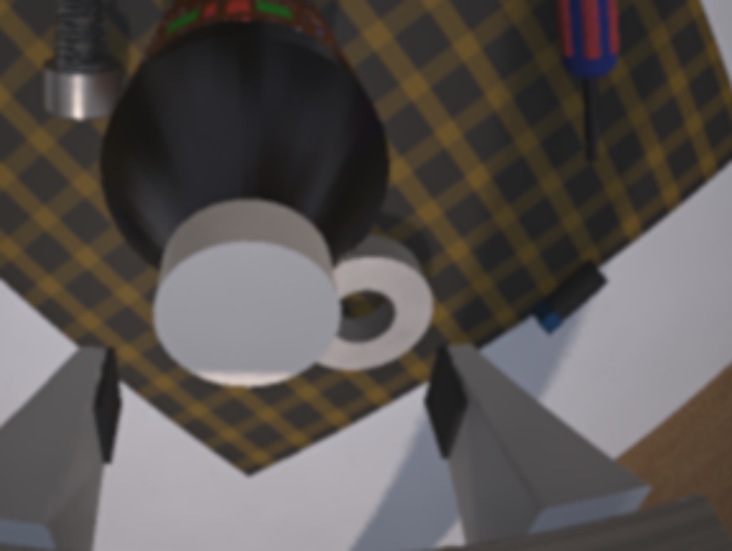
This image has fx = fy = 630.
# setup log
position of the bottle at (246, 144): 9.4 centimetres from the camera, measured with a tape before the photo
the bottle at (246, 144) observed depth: 9.4 centimetres.
